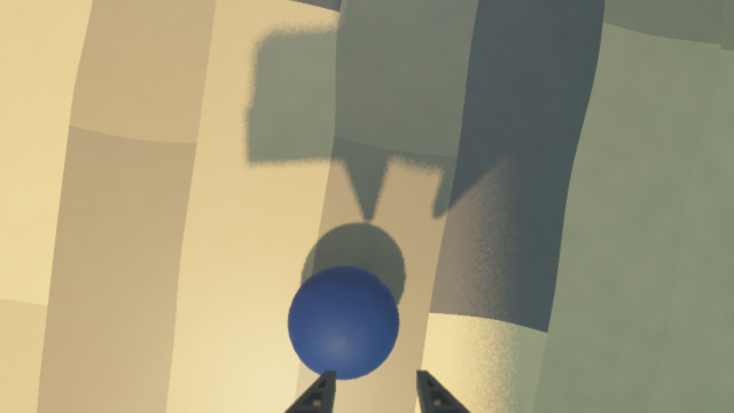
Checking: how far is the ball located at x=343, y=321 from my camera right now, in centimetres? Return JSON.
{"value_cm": 16.3}
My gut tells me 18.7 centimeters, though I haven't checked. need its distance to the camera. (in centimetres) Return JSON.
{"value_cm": 16.3}
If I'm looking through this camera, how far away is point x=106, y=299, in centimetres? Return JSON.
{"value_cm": 20.1}
